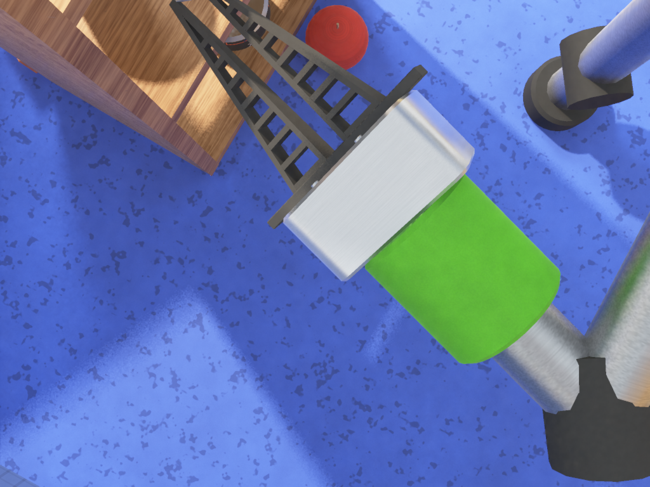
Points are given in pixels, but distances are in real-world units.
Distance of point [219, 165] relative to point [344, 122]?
15.1 in
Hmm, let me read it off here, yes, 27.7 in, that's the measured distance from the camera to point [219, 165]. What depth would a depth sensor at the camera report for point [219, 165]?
27.7 in
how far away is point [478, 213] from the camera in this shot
12.5 in
